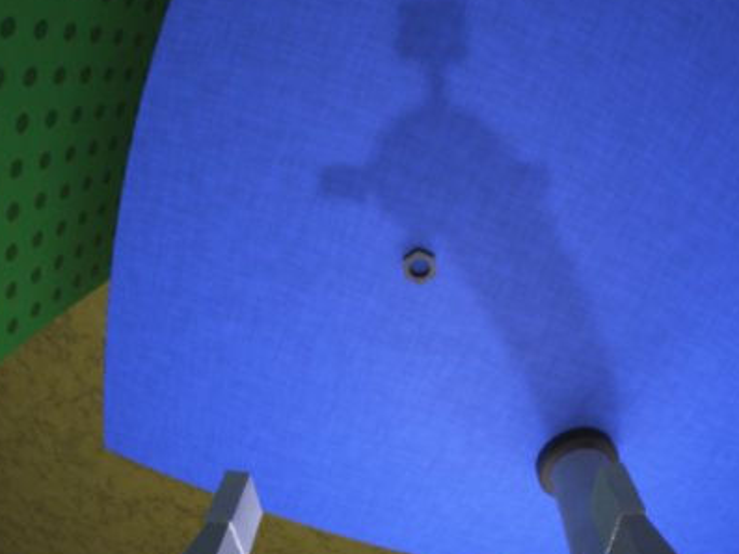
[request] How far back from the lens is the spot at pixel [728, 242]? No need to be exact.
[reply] 14 inches.
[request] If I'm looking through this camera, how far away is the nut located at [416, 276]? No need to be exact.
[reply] 16 inches.
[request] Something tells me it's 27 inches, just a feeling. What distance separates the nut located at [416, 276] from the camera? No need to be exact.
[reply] 16 inches.
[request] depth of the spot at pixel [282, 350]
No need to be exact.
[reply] 18 inches.
